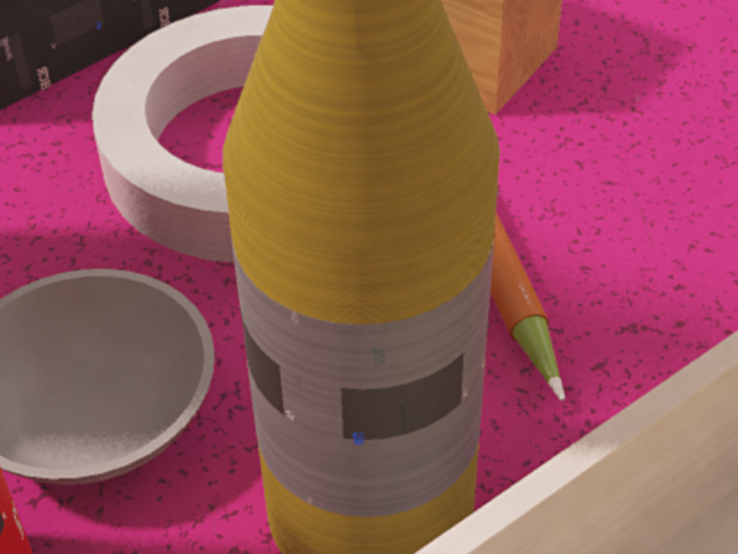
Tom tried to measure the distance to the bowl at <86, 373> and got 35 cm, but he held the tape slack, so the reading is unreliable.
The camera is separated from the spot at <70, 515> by 39.5 cm.
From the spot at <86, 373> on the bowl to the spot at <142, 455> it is 5.5 cm.
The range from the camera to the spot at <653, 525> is 36.8 cm.
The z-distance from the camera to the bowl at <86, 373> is 42.5 cm.
